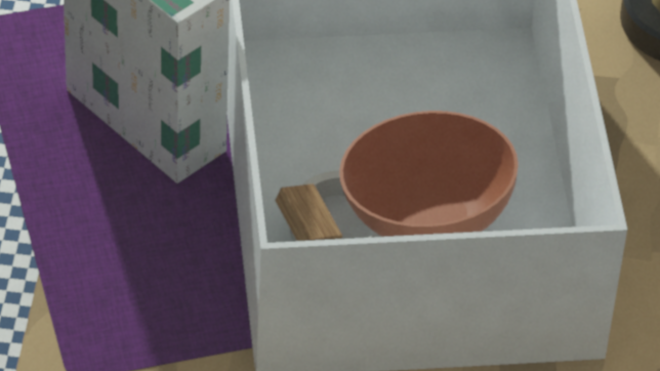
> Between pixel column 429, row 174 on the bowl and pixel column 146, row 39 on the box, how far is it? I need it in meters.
around 0.28 metres
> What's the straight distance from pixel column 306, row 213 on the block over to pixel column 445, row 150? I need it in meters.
around 0.15 metres
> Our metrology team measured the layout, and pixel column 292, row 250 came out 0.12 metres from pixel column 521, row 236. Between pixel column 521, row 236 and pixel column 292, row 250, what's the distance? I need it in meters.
0.12 metres
